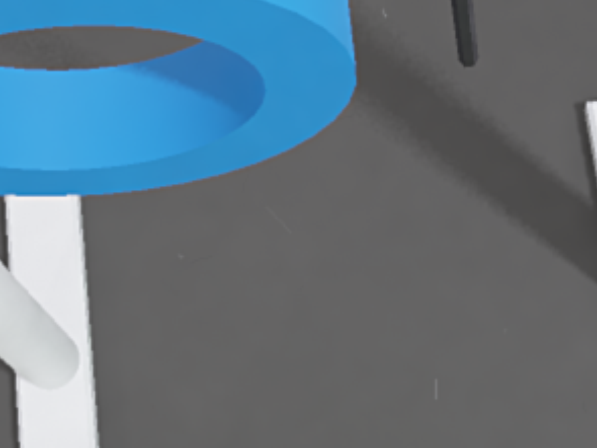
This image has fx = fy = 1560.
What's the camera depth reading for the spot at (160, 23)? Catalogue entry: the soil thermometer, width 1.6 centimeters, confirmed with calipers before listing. About 27.9 centimeters.
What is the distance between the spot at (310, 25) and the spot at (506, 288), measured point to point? Approximately 36.3 centimeters.
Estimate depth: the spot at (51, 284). Looks like 63.5 centimeters.
